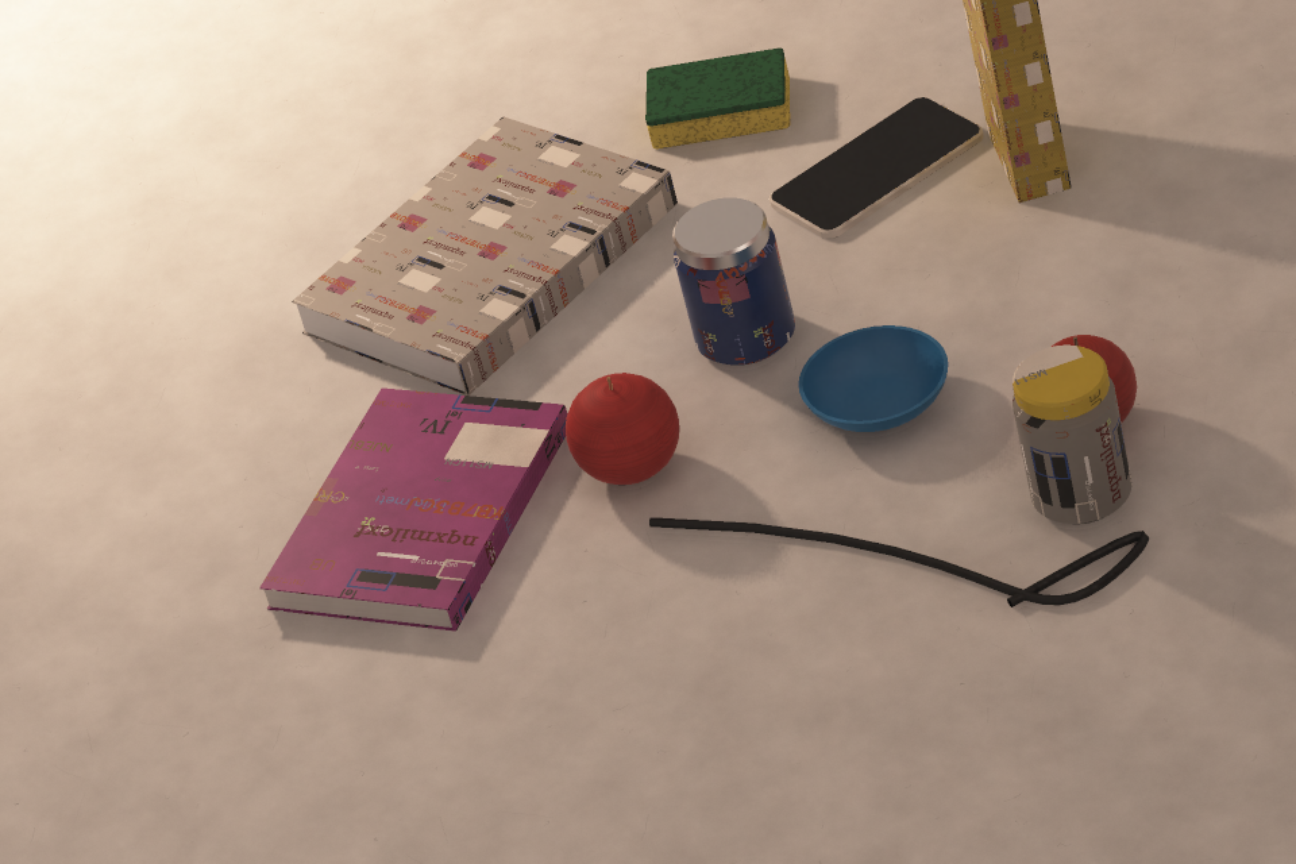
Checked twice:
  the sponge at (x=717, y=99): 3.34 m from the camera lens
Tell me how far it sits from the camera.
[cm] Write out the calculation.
Distance = 334.0 cm (from the question)
So the depth is 334.0 cm.
